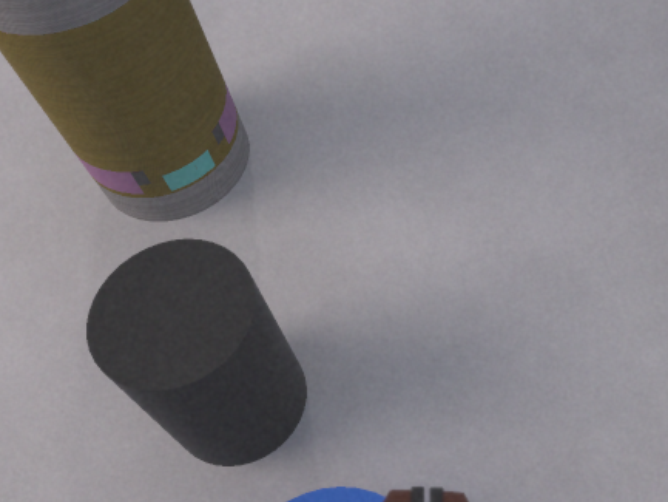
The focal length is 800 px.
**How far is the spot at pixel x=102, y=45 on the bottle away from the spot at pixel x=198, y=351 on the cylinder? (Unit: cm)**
9.5 centimetres

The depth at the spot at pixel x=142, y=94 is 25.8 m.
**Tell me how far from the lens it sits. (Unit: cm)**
It looks closer to 25.8 centimetres, so I'd double-check that 25.8 m.

